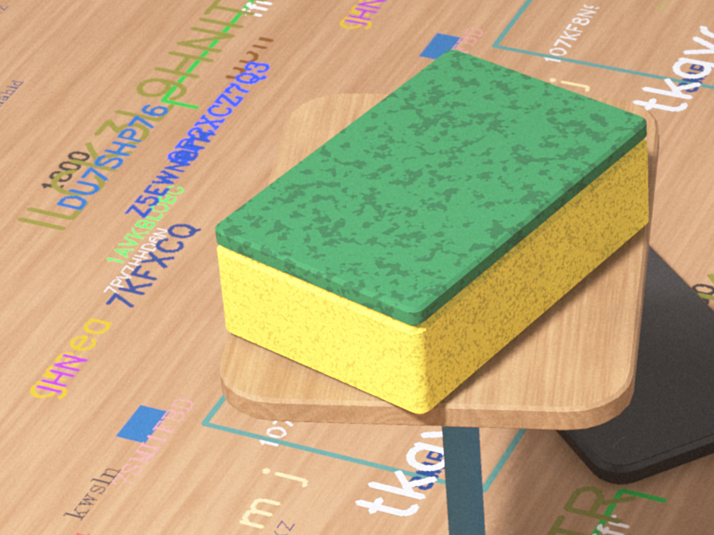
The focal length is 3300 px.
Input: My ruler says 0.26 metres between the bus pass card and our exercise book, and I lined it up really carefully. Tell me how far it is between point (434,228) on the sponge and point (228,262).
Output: about 0.057 metres
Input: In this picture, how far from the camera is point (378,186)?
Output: about 0.903 metres
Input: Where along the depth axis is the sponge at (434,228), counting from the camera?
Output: about 0.885 metres
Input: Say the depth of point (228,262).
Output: about 0.895 metres
